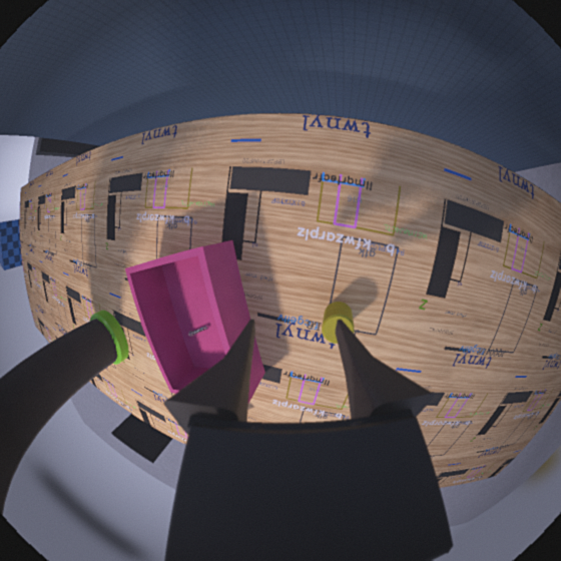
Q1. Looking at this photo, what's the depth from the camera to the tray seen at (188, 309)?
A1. About 22.8 cm.

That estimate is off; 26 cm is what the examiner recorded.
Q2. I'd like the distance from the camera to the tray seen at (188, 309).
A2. The stated value is 26 cm.

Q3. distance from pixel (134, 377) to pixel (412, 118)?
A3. It comes to 85.4 cm.

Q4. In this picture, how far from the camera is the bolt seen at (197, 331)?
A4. Depth: 25.8 cm.

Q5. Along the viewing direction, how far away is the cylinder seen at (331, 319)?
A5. 18.6 cm.

